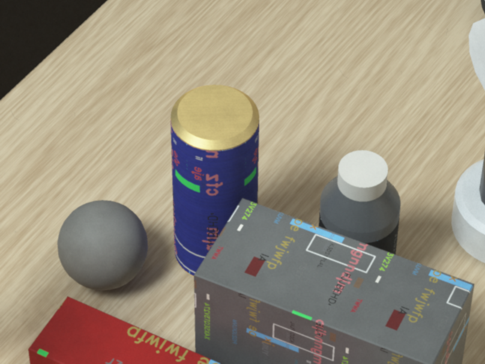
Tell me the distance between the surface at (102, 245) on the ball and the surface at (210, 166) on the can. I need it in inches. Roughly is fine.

4 inches

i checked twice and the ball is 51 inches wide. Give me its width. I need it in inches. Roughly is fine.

That 51 inches doesn't fit this picture. I'd estimate 2 inches.

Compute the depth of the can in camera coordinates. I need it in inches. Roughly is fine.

46 inches

